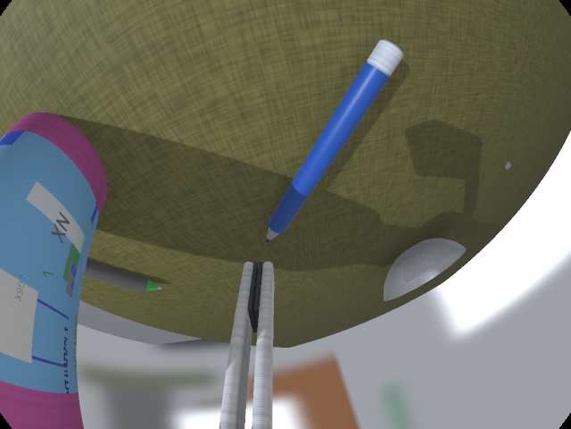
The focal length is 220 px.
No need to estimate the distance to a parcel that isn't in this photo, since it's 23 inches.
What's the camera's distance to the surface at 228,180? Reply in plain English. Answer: Seen from the camera, the surface at 228,180 lies at a depth of 4 inches.
